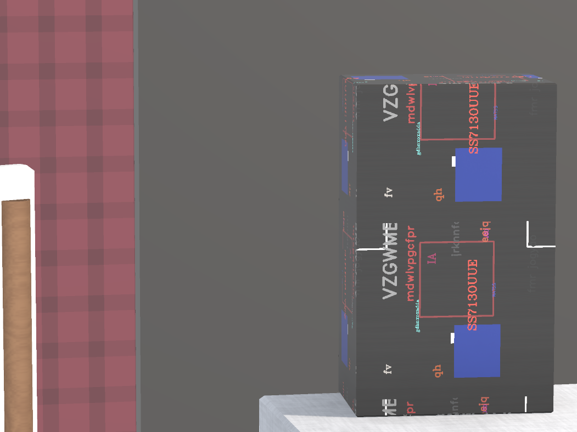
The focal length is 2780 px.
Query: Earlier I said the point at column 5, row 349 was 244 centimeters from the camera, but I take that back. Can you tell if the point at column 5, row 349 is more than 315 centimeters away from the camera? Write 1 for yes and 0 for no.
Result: 0
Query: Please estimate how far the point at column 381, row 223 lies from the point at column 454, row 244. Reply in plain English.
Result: Measured in 3D, the distance from the point at column 381, row 223 to the point at column 454, row 244 is 4 centimeters.
